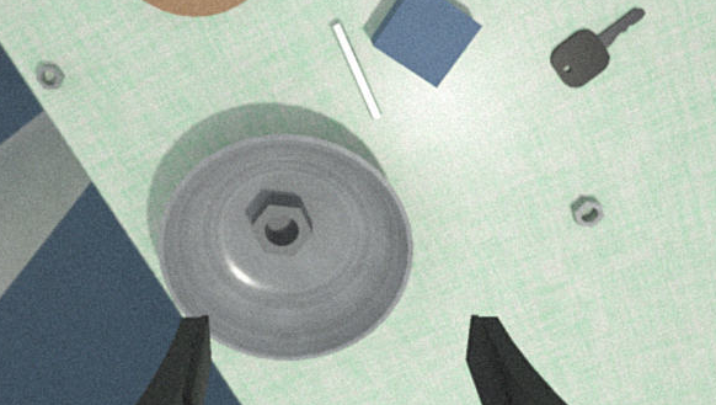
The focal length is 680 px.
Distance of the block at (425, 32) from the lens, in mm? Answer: Approximately 361 mm.
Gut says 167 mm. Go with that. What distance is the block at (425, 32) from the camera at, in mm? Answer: Close to 361 mm.
